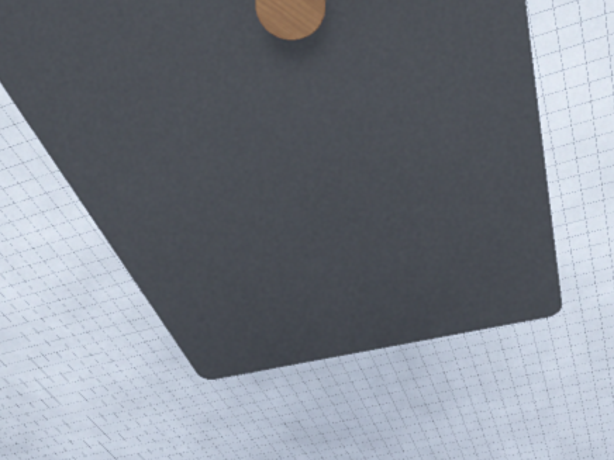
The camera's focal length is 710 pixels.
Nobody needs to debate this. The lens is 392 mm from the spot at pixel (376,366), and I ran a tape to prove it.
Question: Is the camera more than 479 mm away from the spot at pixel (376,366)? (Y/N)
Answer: N

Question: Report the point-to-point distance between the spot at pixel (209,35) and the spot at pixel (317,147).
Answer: 63 mm

